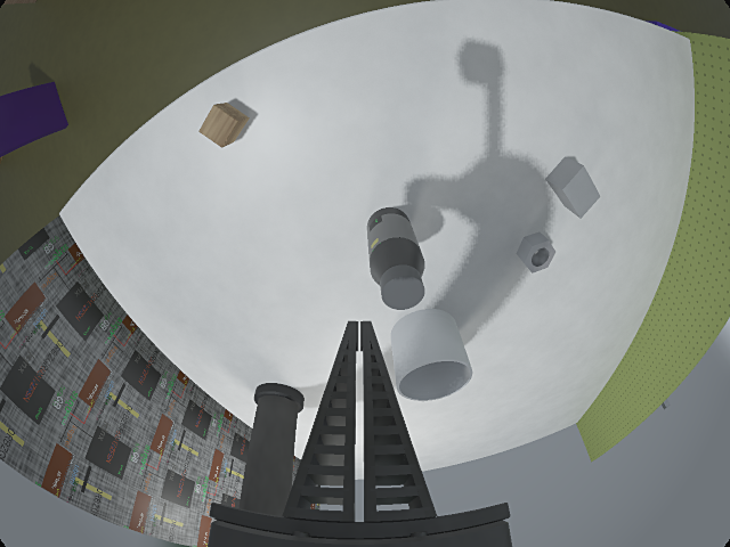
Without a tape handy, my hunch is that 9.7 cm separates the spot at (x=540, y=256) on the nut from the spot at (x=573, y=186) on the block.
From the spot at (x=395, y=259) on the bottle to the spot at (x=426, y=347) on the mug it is 13.8 cm.
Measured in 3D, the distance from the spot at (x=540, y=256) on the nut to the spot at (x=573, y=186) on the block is 9.9 cm.
